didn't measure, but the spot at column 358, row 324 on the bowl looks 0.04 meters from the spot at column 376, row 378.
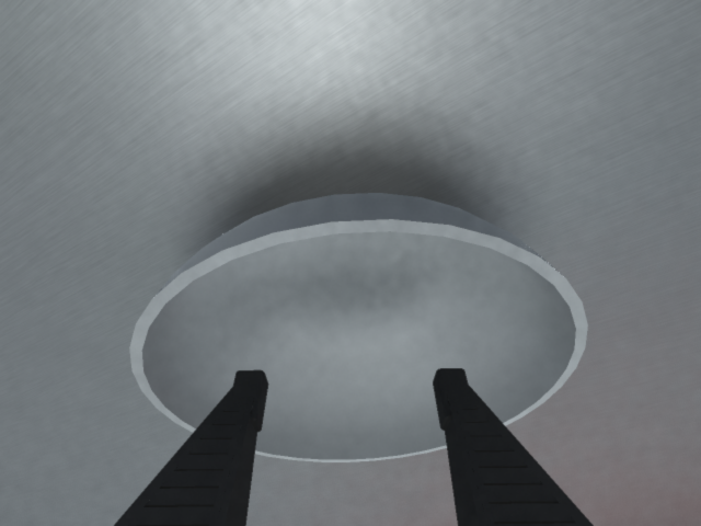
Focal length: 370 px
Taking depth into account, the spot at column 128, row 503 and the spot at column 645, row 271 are 0.44 meters apart.
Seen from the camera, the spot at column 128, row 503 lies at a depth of 0.35 meters.
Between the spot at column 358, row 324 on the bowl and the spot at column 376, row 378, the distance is 0.03 meters.
